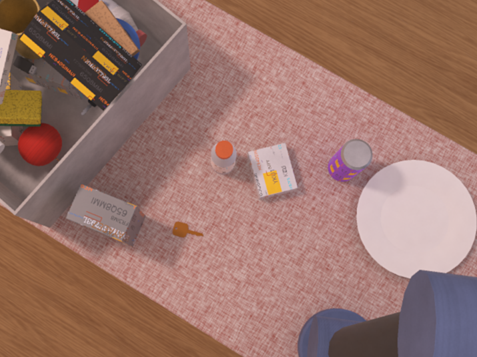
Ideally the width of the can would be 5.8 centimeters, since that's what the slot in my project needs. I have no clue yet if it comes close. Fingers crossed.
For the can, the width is 4.9 centimeters.
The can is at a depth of 110 centimeters.
